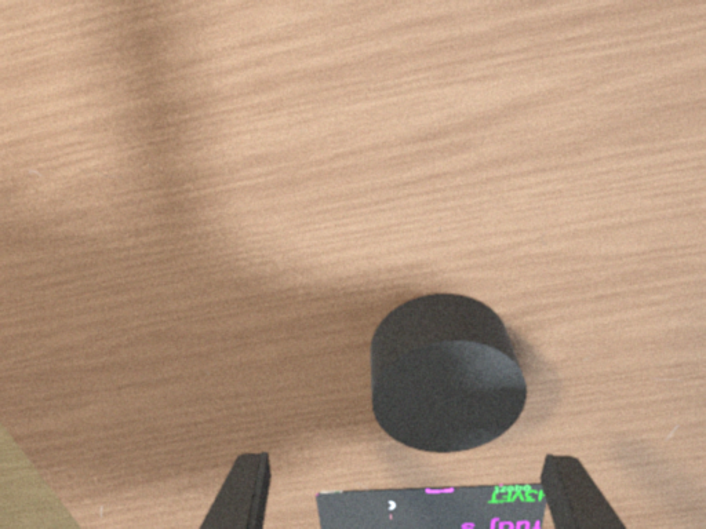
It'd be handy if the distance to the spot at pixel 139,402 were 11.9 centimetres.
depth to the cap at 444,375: 14.9 centimetres
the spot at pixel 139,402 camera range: 18.5 centimetres
